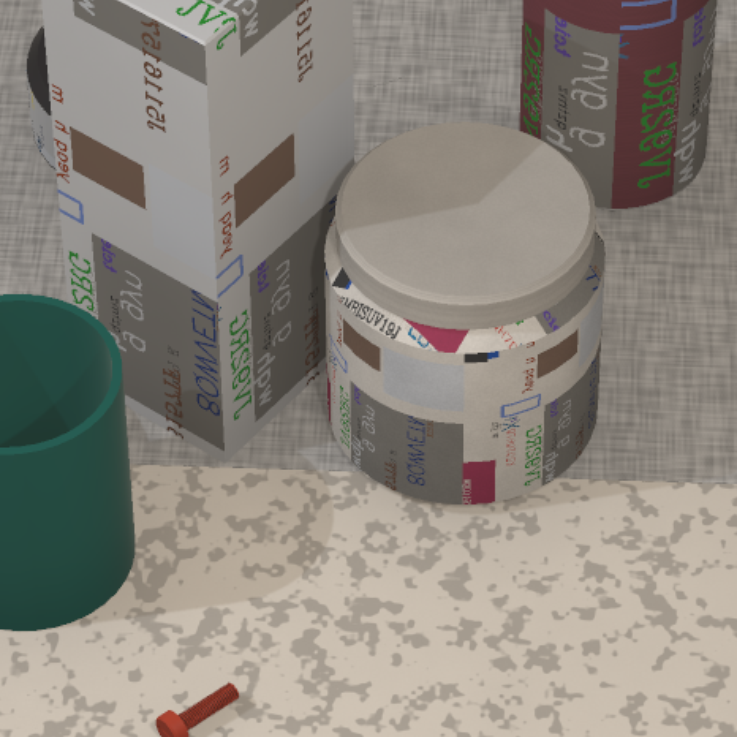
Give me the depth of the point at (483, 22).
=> 150 cm
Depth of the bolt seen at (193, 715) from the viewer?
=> 127 cm
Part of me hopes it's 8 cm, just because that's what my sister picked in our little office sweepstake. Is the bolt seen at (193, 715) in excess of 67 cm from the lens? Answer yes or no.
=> Yes
